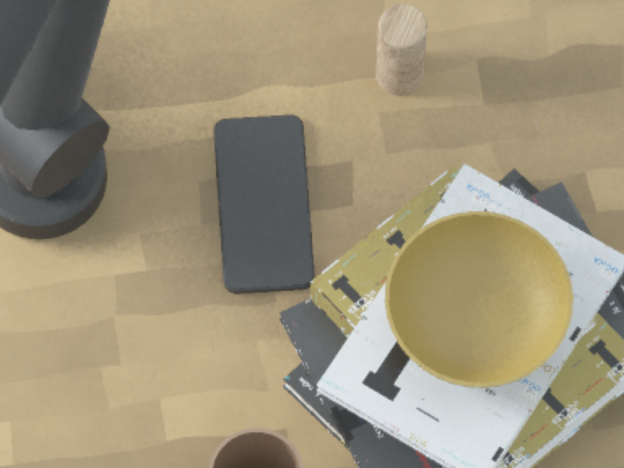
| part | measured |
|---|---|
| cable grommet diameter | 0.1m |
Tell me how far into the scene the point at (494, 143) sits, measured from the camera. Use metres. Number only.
3.24

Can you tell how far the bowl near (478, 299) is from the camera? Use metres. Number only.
3.11

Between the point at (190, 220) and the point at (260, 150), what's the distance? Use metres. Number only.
0.08

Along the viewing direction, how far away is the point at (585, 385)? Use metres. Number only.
3.1

